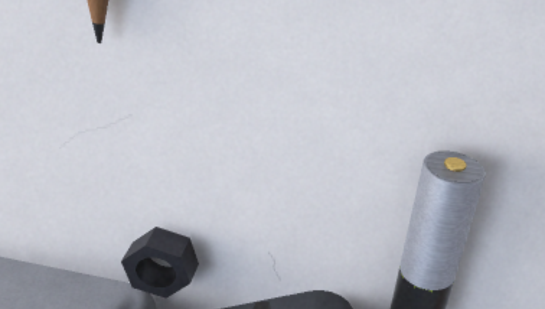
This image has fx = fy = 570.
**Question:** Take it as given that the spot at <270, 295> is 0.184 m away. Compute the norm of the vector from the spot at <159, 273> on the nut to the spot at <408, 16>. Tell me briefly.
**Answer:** 0.106 m

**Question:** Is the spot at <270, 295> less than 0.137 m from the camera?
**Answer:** No

